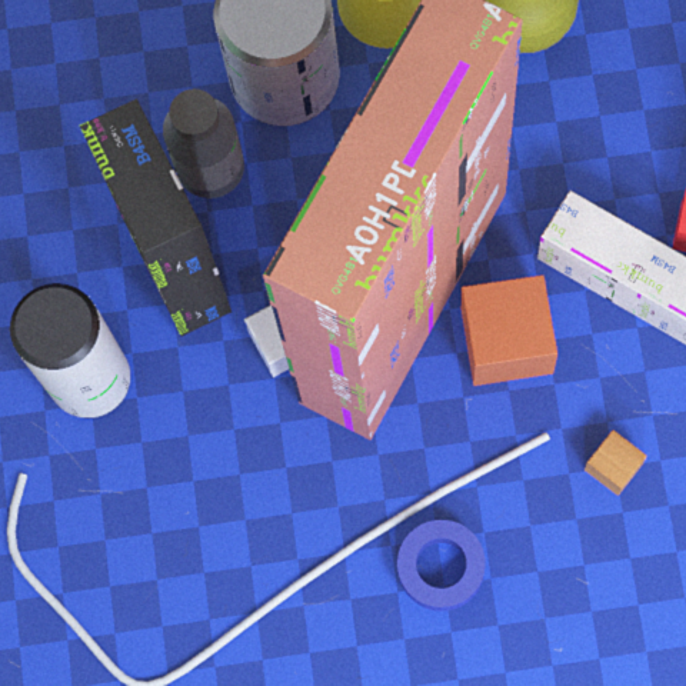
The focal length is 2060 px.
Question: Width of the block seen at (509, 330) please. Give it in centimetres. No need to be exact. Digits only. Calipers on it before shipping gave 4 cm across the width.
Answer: 4

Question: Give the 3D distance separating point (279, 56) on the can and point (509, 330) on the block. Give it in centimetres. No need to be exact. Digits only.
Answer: 17

